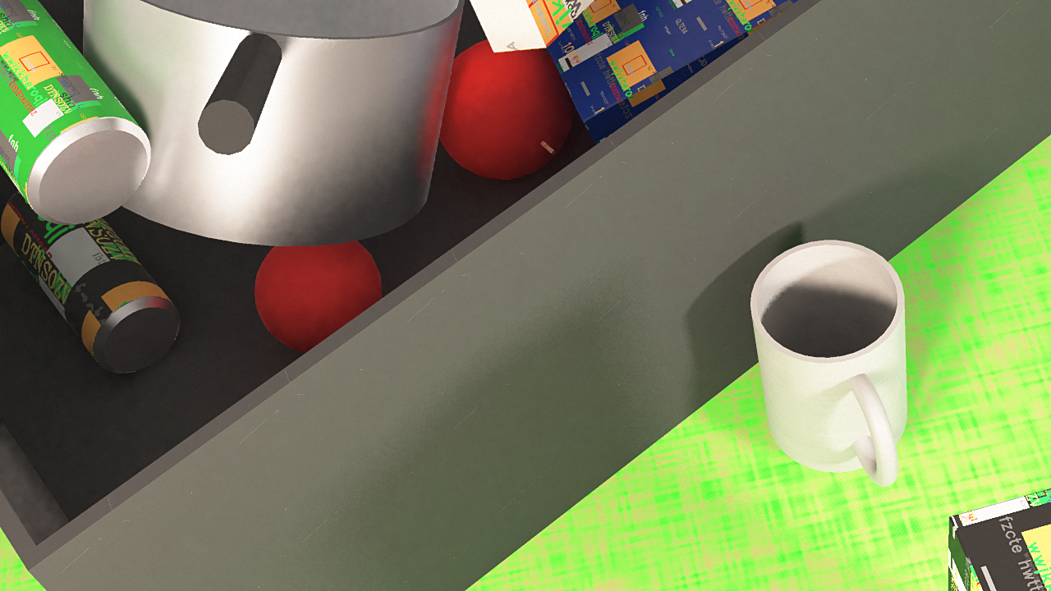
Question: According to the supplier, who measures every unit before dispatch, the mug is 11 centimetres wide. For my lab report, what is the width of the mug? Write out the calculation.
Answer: Actual span ≈ 11.0 cm (your figure)
So the width is 11.0 cm.
